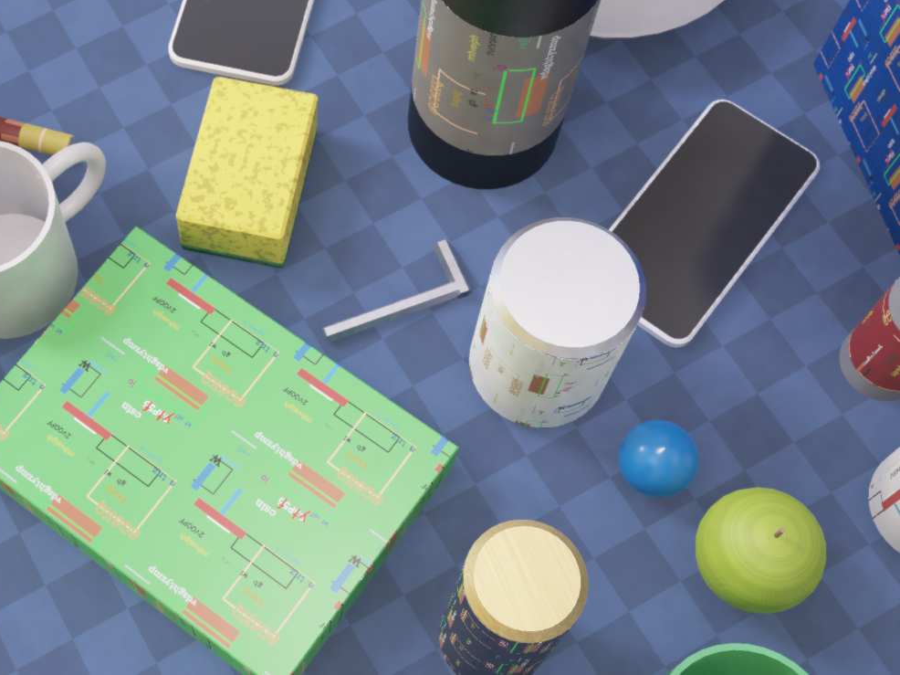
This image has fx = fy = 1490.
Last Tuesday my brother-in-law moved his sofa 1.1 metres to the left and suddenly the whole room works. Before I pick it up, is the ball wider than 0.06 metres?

no

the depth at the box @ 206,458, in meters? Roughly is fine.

0.76 metres

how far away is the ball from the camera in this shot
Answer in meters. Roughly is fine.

0.75 metres

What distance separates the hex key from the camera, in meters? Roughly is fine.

0.82 metres

